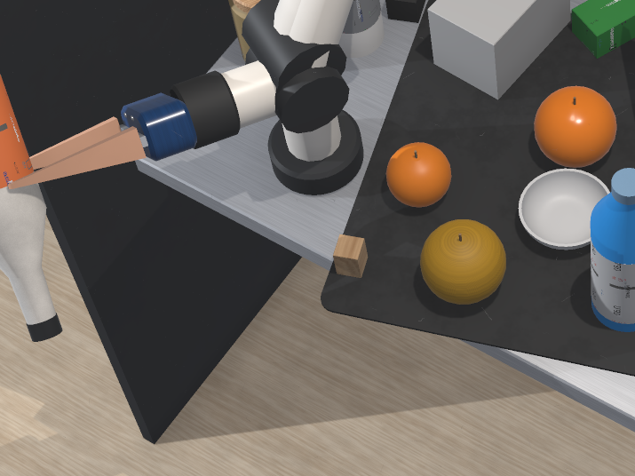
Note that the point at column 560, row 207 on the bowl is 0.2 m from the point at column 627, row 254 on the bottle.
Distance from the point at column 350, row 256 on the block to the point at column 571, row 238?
0.22 m
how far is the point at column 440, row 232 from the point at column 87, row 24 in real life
0.54 m
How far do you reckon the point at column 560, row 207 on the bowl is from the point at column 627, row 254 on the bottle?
0.2 m
